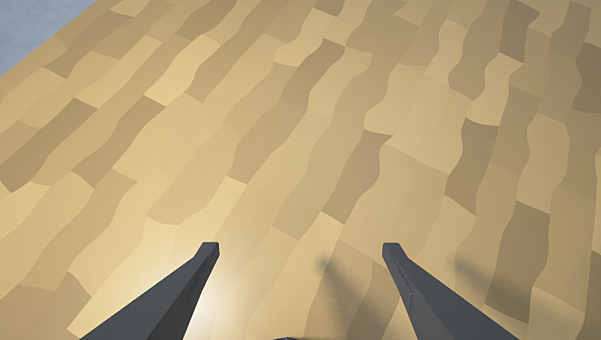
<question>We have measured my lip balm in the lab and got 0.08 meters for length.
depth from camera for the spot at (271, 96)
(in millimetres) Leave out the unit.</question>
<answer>381</answer>
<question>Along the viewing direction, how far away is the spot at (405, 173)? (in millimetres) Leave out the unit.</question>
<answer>338</answer>
